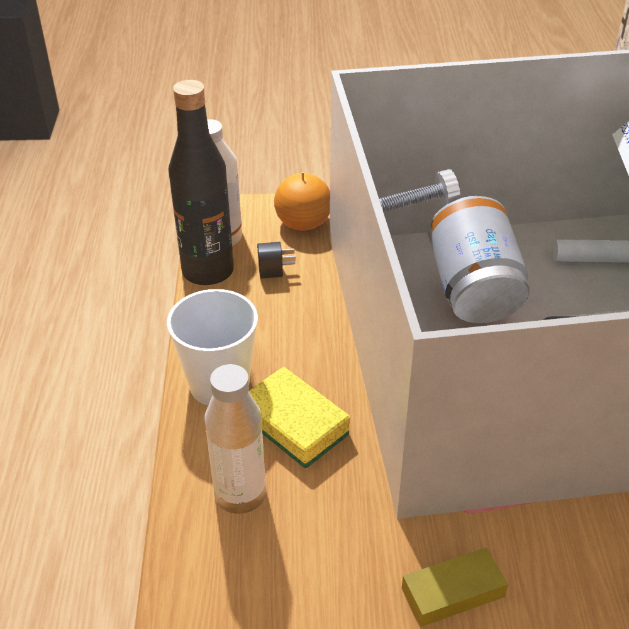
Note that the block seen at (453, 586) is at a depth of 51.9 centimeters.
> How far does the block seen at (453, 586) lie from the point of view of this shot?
51.9 centimeters
